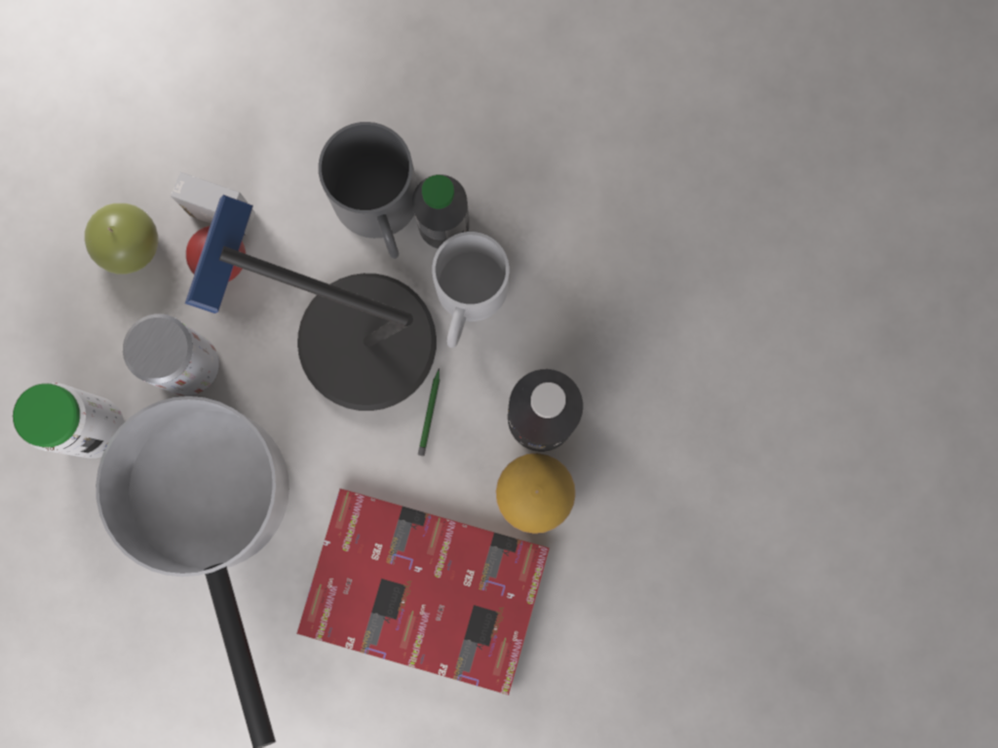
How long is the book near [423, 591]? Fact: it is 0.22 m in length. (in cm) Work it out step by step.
Actual size ~ 22.0 cm, as given
So the length is 22.0 cm.
